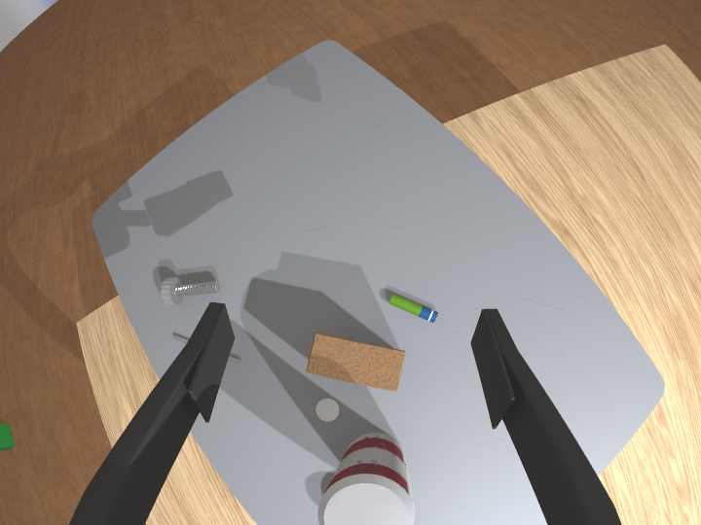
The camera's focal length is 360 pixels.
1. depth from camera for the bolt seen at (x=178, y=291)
329 millimetres
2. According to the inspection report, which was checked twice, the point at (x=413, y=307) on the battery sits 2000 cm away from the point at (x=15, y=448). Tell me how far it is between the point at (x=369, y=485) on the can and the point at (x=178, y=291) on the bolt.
259 millimetres
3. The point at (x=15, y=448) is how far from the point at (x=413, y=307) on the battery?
2000 cm can't be right. It looks like about 1959 millimetres.
